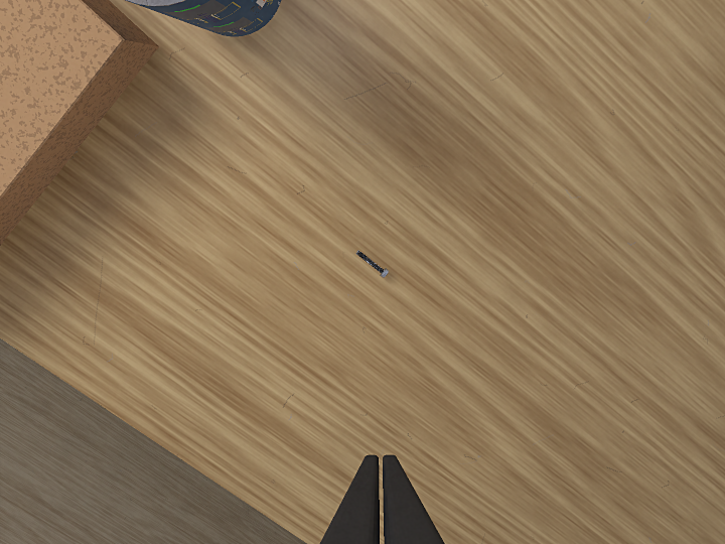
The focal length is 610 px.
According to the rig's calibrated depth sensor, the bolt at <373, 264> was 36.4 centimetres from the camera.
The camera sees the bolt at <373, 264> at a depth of 36.4 centimetres.
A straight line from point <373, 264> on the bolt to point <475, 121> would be 10.2 centimetres long.
